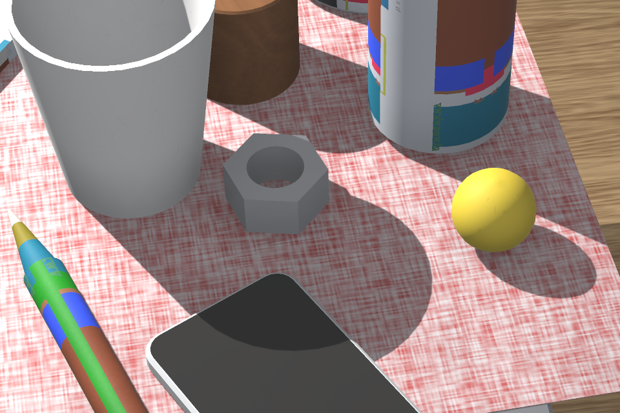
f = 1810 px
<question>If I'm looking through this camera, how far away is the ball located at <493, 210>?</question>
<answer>28.5 in</answer>
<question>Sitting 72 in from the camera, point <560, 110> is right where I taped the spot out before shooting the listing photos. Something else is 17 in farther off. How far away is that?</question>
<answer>89 in</answer>
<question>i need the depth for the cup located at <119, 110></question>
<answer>27.8 in</answer>
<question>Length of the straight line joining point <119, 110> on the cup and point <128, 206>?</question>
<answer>2.5 in</answer>
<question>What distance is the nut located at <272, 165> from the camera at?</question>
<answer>30.5 in</answer>
